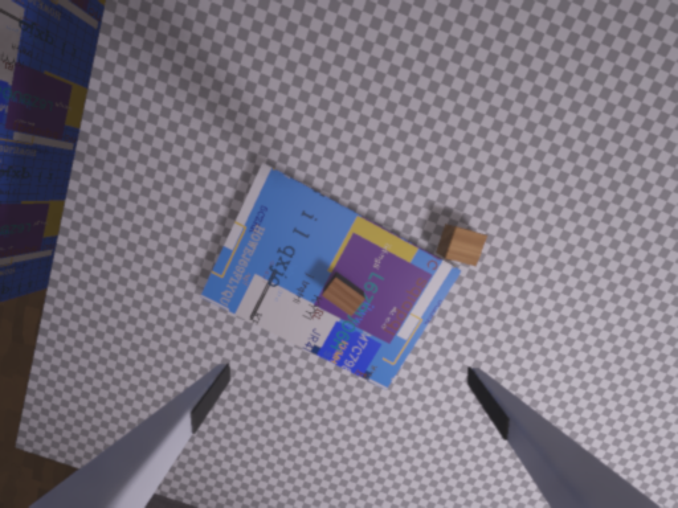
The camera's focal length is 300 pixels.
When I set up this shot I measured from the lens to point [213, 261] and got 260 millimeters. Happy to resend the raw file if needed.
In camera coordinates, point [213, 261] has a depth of 260 millimeters.
